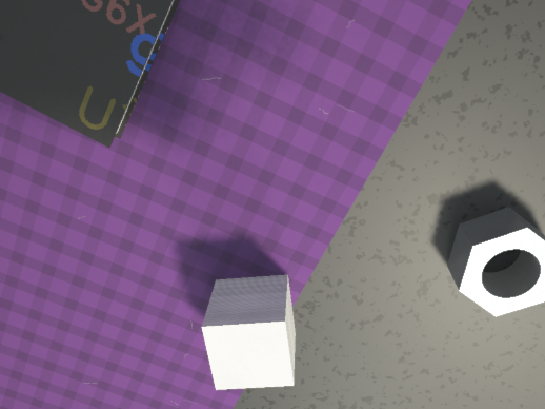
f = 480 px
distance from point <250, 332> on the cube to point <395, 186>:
74 mm
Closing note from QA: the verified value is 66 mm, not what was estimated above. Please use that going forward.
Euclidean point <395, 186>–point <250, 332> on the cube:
66 mm
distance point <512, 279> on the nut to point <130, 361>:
147 mm
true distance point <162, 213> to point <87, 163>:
29 mm
